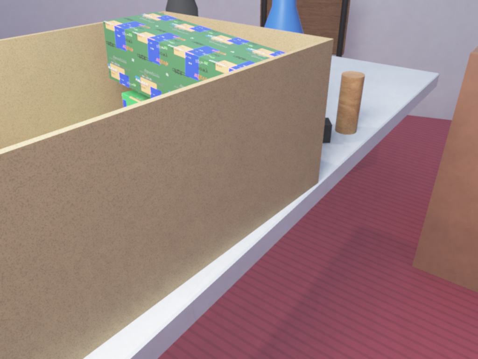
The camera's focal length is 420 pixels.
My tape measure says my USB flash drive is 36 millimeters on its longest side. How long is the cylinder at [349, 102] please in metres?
0.092
